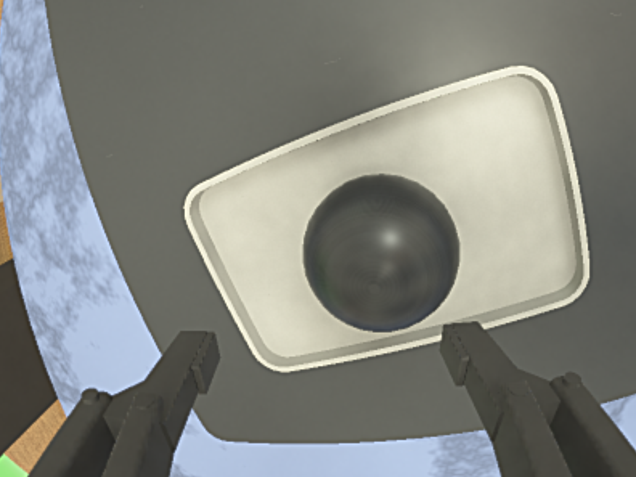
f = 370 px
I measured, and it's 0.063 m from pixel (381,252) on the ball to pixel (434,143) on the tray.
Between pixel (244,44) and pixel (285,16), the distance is 0.021 m.
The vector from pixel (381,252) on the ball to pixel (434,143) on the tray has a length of 0.063 m.
